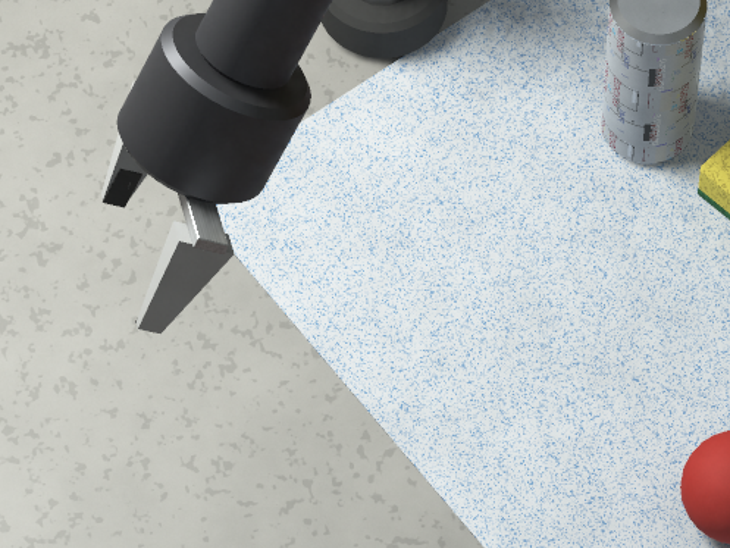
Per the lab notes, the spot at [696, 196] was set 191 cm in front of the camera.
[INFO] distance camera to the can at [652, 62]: 184 cm.
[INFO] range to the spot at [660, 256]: 190 cm.
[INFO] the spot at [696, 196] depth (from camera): 191 cm.
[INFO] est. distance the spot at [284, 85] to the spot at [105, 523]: 38 cm.
